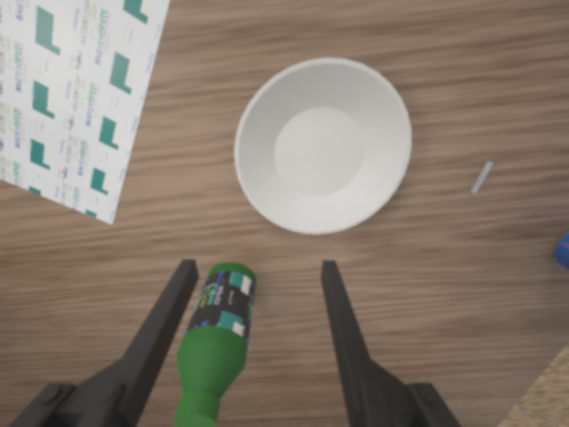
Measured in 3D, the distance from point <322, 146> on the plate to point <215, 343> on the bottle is 18.4cm.
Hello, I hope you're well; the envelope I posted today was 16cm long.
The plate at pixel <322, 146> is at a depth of 19.7cm.
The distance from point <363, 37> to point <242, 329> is 25.2cm.
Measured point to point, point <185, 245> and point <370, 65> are 24.1cm apart.
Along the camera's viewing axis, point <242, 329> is 20.8cm out.
